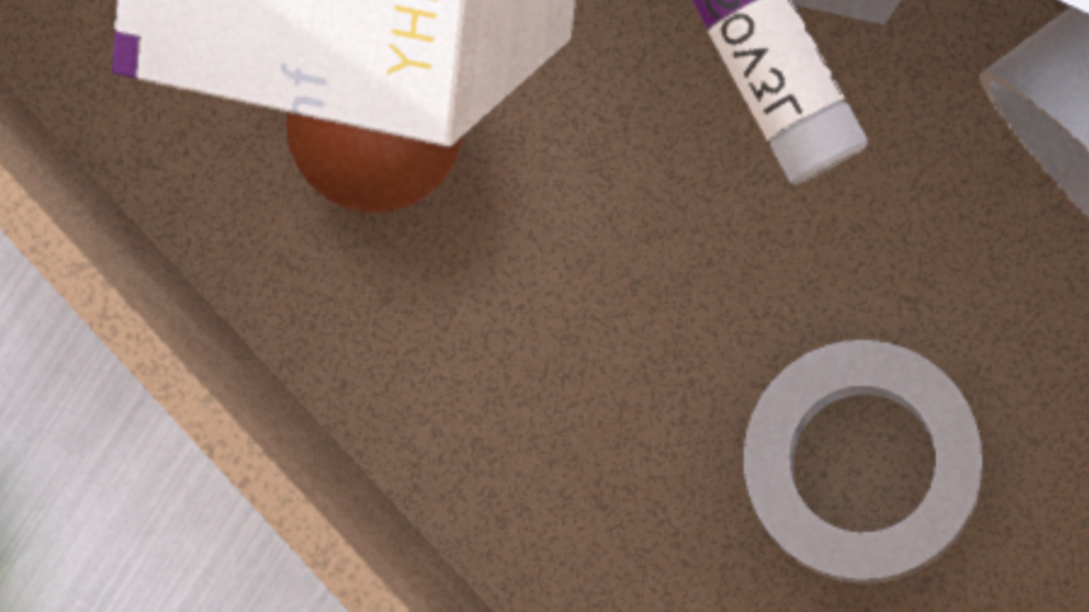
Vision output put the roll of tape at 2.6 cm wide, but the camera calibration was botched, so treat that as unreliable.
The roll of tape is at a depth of 93 cm.
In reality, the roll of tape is 5.1 cm wide.
